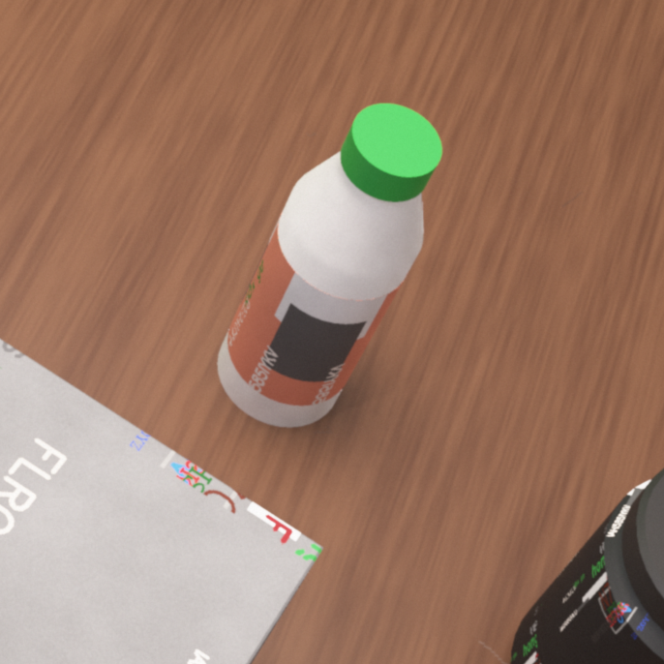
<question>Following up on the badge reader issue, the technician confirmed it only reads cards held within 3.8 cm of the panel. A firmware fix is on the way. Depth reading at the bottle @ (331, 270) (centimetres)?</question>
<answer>~62.8 cm</answer>
